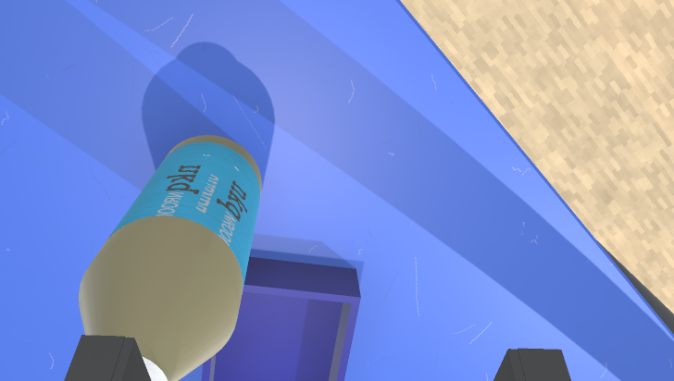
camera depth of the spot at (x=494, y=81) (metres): 1.012
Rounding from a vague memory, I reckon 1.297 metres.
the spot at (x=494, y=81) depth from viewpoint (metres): 1.012
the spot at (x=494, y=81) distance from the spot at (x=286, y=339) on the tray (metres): 0.75
